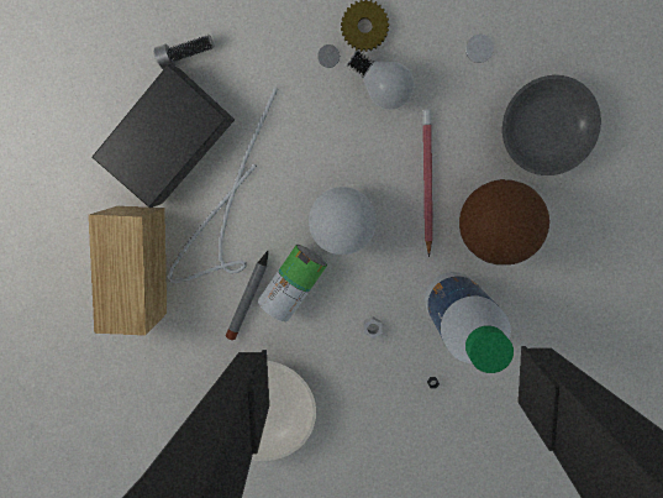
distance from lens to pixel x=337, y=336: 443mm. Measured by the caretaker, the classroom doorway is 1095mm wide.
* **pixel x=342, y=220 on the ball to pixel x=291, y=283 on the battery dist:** 71mm
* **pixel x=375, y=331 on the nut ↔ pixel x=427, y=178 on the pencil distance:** 137mm
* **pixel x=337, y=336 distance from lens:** 443mm
